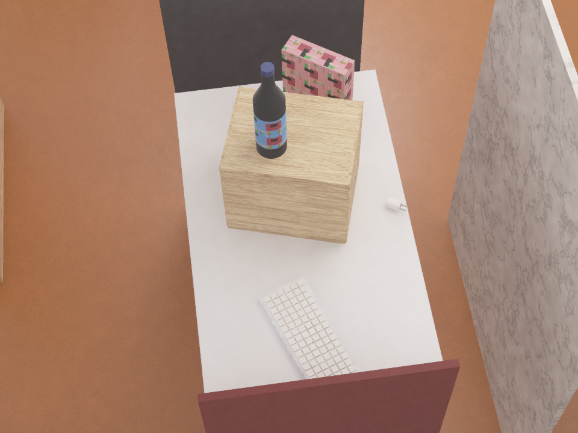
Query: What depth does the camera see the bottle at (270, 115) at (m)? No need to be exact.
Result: 2.4
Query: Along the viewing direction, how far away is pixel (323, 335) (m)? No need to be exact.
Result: 2.6
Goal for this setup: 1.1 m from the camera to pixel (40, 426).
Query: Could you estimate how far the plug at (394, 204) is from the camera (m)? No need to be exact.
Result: 2.8
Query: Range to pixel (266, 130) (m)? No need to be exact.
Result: 2.4
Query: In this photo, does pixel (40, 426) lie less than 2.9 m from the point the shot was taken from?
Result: Nope.
